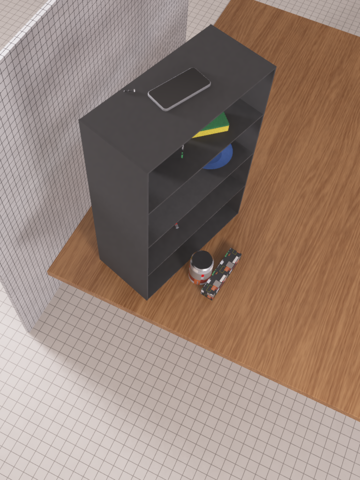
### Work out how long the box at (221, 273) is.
The true length of the box at (221, 273), not its pixel size, is 19 cm.

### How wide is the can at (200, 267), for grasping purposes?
Measured across, the can at (200, 267) comes to 7 cm.

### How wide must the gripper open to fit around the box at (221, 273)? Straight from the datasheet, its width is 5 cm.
The width across the box at (221, 273) works out to 5 cm.

